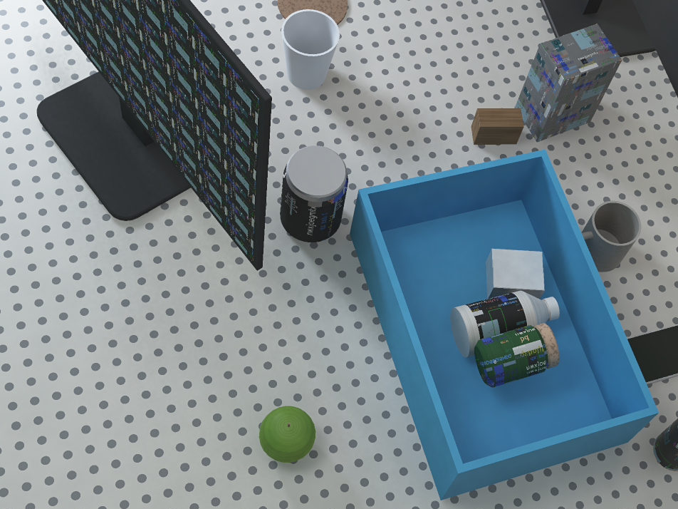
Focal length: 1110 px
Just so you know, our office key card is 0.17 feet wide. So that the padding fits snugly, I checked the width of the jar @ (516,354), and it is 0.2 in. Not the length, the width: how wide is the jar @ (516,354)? I think there's been a mix-up: it looks like 0.2 feet, not 0.2 in.
